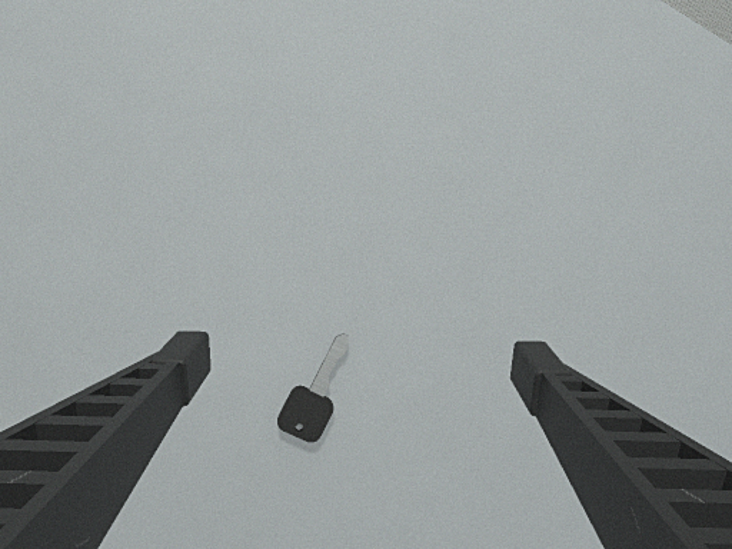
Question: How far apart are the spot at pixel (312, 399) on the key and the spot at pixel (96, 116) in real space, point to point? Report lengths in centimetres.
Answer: 17 centimetres

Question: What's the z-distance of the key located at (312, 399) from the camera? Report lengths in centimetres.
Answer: 25 centimetres

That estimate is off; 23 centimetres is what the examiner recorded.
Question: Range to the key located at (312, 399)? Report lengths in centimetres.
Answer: 23 centimetres

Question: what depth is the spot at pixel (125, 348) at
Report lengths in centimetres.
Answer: 22 centimetres

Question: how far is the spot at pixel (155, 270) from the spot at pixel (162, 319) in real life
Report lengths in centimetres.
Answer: 2 centimetres

